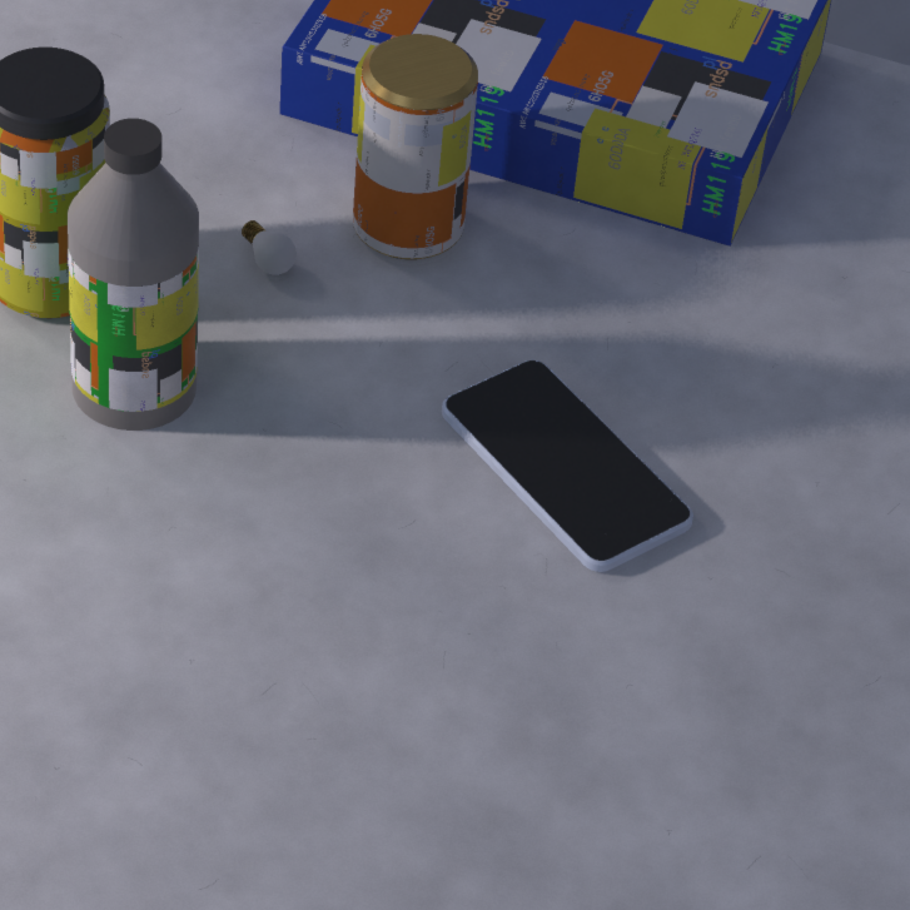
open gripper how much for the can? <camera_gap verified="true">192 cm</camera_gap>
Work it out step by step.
Distance ≈ 192.0 cm (your figure)
Endpoints: (357, 141), (470, 151)
Size in the image = √((470 − 357)² + (151 − 141)²) = 113 px
Focal length ≈ 3050 px
True size = distance × size in the image / focal length = 192.0 × 113 / 3050 = 7.1 cm
